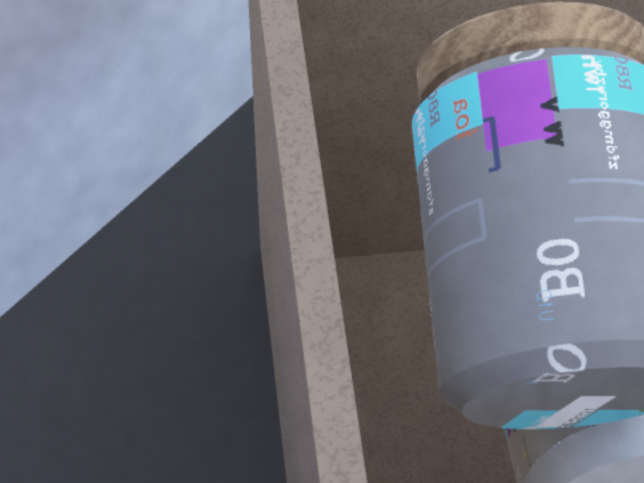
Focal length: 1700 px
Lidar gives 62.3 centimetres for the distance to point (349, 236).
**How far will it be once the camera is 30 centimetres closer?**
32.3 centimetres

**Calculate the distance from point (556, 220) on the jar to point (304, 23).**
About 17 centimetres

